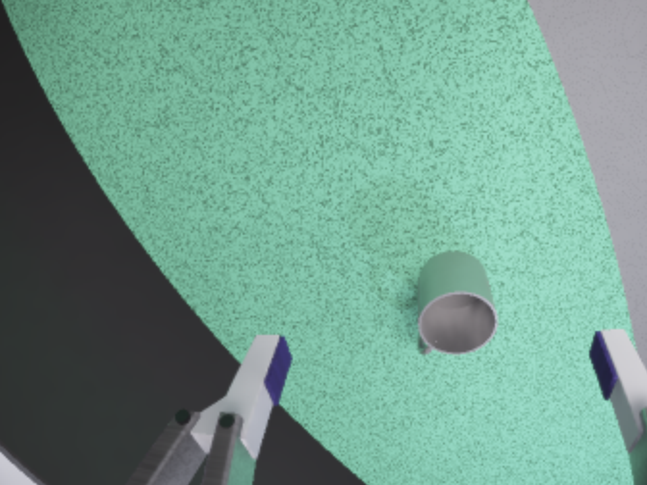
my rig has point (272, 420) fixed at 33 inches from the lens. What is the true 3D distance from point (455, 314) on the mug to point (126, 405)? 19.6 inches
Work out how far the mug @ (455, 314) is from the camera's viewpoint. 19.6 inches
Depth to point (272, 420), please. 33 inches
